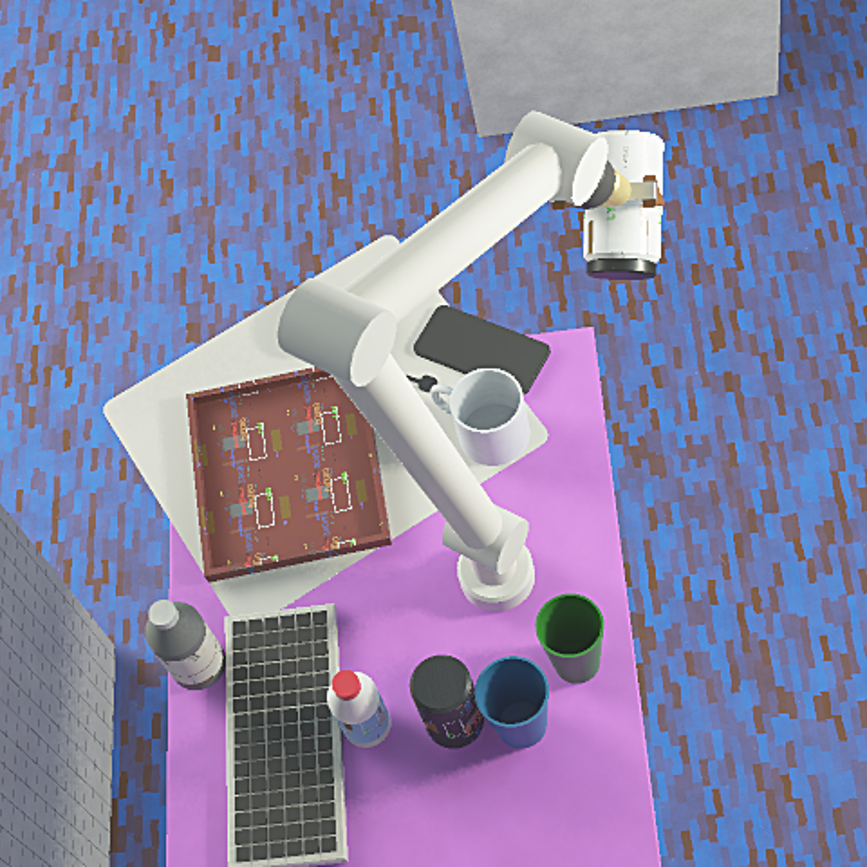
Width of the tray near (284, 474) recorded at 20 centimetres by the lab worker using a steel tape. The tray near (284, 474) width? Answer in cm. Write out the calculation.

Real size ≈ 20.0 cm (from the question)
So the width is 20.0 cm.
